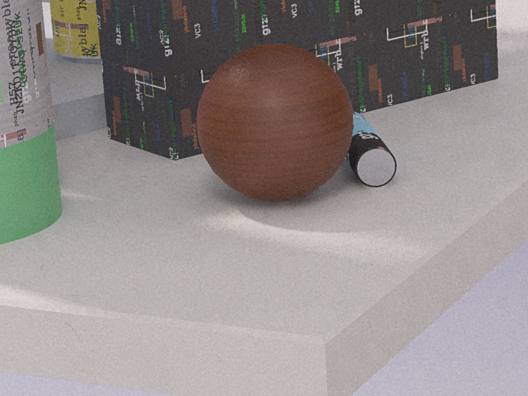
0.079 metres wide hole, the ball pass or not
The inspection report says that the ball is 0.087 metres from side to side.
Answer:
no
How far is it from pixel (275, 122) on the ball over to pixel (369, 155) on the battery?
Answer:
approximately 0.081 metres
